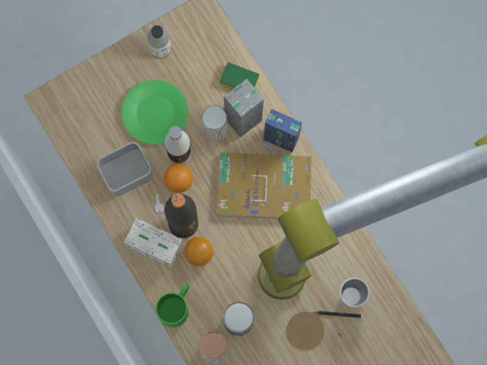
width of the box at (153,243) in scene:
0.07 m
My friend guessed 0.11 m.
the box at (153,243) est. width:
0.07 m
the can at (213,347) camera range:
2.78 m
